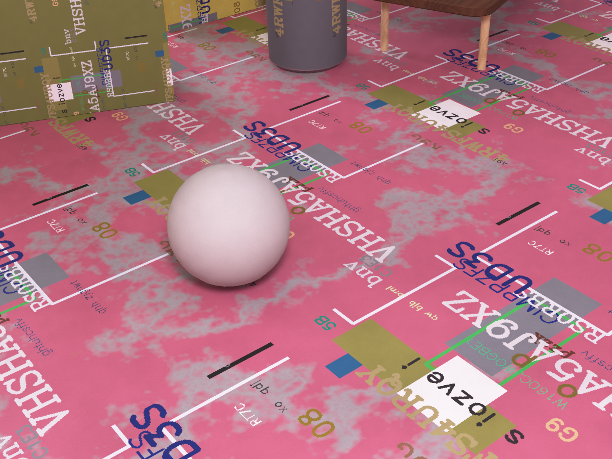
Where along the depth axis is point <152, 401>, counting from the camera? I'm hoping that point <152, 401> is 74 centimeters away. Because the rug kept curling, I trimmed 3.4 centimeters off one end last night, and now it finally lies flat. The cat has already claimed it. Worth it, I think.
The depth is 41.6 centimeters.
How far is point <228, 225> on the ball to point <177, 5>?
I get 41.5 centimeters.
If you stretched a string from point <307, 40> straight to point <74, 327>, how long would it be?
approx 33.9 centimeters
